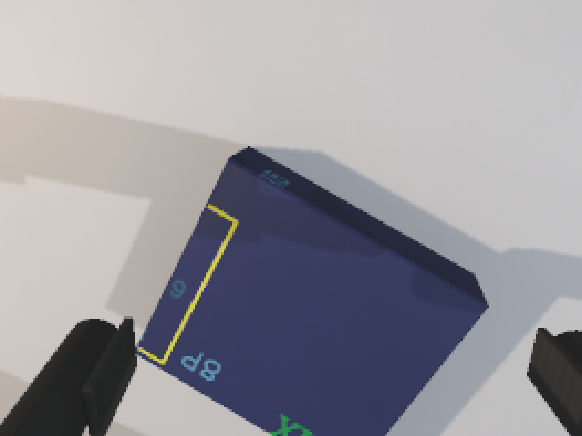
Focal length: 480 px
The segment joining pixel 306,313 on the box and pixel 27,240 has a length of 4.4in.
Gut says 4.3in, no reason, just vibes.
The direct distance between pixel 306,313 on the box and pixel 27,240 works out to 4.4in.
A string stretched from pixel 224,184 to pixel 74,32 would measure 2.9in.
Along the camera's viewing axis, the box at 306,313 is 5.5in out.
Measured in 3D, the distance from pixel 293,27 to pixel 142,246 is 3.5in.
